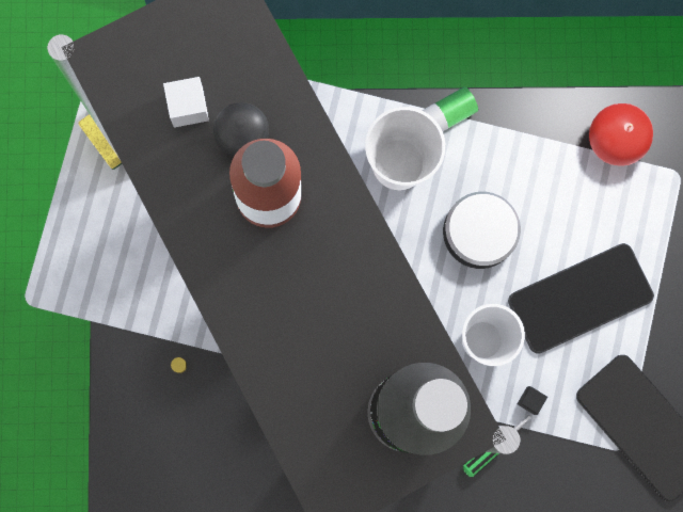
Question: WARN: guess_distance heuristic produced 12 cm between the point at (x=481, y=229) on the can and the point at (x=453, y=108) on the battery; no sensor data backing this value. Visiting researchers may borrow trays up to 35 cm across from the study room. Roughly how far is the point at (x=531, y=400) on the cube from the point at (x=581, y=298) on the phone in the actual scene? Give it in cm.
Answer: 13 cm.

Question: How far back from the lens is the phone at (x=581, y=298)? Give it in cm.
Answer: 136 cm.

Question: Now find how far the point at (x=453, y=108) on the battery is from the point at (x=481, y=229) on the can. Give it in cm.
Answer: 14 cm.

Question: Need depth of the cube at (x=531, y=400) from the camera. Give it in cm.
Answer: 133 cm.

